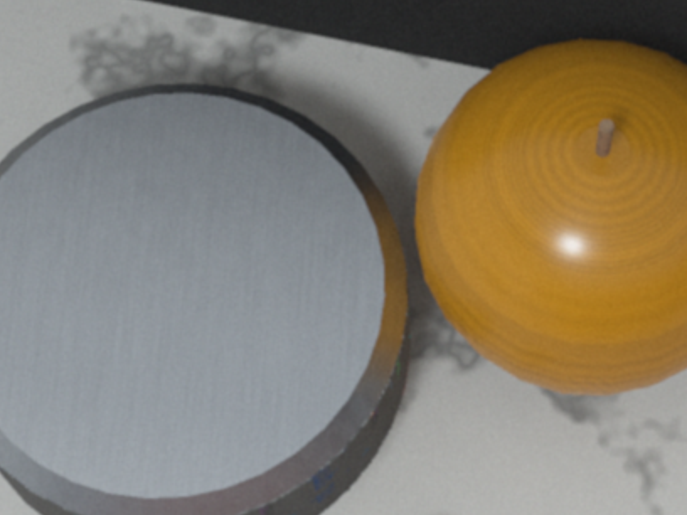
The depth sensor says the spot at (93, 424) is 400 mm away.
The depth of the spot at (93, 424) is 400 mm.
